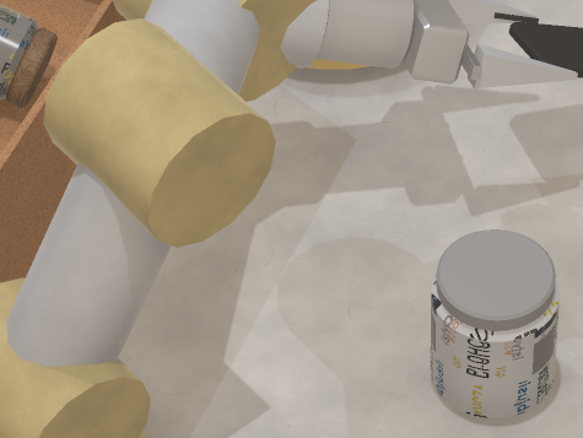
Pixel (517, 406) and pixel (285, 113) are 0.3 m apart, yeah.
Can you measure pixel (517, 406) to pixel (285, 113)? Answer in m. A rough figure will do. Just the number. 0.3
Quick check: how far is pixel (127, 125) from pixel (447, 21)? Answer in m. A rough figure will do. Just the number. 0.3
